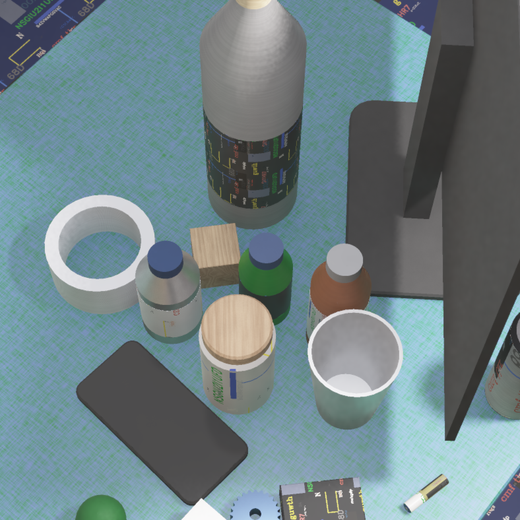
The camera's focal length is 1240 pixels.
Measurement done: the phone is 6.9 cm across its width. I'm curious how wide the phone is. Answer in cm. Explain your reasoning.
Actual size = 6.9 cm (from the question)
So the width is 6.9 cm.
